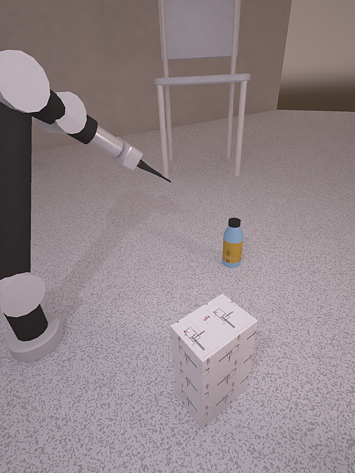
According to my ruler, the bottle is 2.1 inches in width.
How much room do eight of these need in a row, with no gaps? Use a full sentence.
That comes to 16.8 inches.
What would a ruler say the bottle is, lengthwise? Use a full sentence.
The longest visible dimension of the bottle is 6 inches.
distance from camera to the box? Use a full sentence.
The box is at a depth of 12.9 inches.
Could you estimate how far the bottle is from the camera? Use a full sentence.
The range from the camera to the bottle is 28.4 inches.
